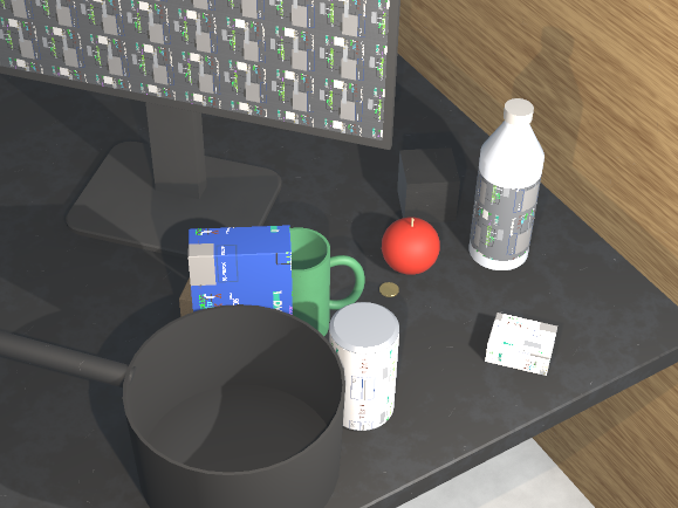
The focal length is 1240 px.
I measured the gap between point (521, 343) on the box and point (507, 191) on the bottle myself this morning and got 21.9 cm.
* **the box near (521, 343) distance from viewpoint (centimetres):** 171.5
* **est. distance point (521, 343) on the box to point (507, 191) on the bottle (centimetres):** 21.9
